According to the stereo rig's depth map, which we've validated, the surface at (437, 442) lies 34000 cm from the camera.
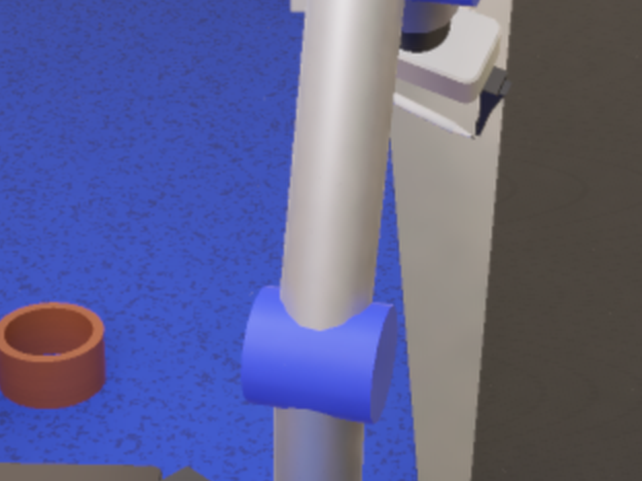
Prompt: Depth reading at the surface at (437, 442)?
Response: About 249.8 cm, going by the photo. Is 34000 cm a typo?

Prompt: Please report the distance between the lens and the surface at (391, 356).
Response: Approximately 110.9 cm.

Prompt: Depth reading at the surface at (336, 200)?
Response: Approximately 103.8 cm.

